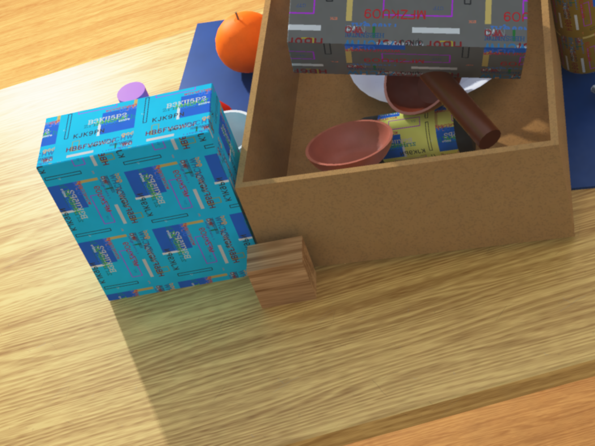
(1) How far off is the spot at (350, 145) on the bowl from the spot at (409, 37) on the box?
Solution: roughly 0.15 meters
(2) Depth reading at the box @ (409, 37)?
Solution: The camera is 1.26 meters from the box @ (409, 37).
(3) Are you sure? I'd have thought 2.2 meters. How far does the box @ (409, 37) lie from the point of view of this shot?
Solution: Approximately 1.26 meters.
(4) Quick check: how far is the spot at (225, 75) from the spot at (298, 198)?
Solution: Just about 0.37 meters.
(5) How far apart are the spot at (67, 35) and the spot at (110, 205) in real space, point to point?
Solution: It comes to 1.66 meters.
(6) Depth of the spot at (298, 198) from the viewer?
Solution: Depth: 1.27 meters.
